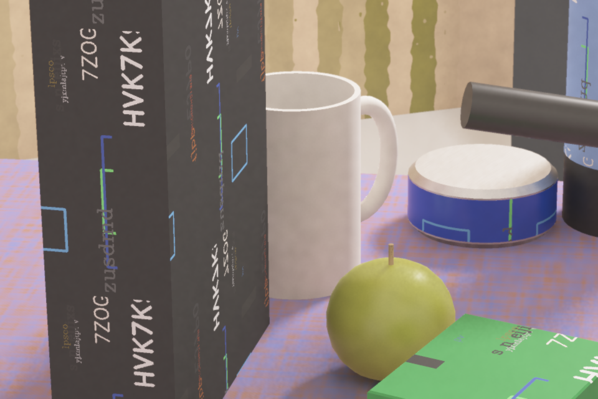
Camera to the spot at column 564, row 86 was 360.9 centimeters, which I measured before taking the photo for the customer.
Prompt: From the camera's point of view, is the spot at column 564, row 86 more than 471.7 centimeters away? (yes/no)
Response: No.

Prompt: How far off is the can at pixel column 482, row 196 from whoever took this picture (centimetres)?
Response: 114.6 centimeters.

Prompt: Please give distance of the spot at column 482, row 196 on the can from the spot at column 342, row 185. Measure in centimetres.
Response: 10 centimeters.

